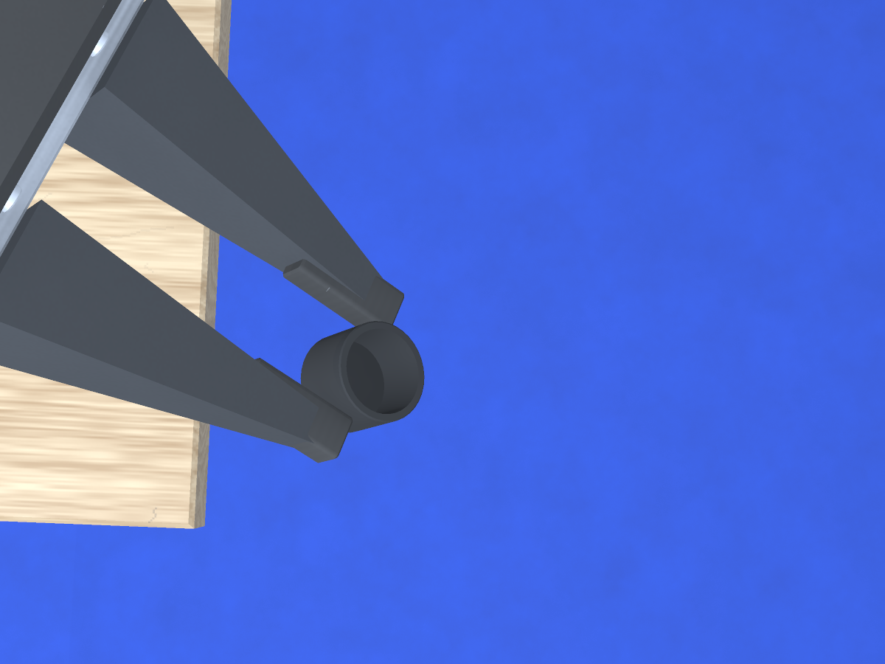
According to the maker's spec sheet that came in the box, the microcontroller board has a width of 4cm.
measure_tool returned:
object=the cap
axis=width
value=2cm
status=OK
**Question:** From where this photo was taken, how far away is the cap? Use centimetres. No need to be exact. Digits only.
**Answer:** 29

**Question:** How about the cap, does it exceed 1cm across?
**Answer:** yep

